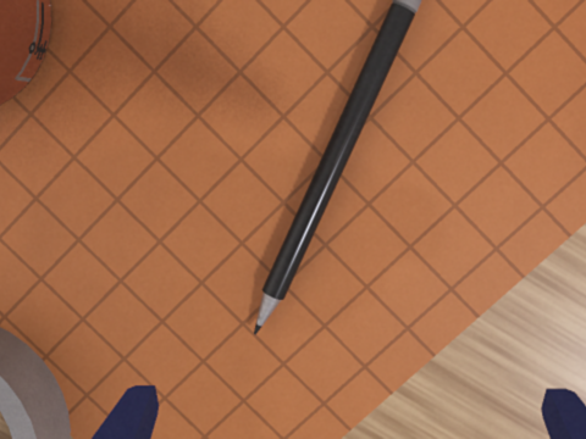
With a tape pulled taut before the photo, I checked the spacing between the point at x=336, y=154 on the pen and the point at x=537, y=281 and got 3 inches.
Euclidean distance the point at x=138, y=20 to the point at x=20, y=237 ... 3 inches
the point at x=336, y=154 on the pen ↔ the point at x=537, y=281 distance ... 3 inches
